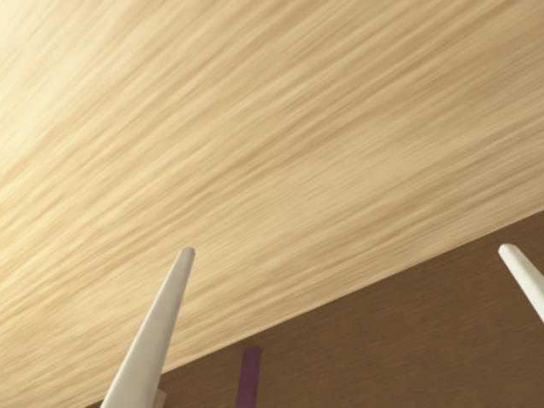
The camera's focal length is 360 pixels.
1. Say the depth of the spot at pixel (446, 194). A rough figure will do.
12 inches
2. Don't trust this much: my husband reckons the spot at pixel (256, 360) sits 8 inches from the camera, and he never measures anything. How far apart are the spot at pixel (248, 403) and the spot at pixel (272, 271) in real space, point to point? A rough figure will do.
63 inches
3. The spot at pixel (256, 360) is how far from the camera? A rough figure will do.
74 inches
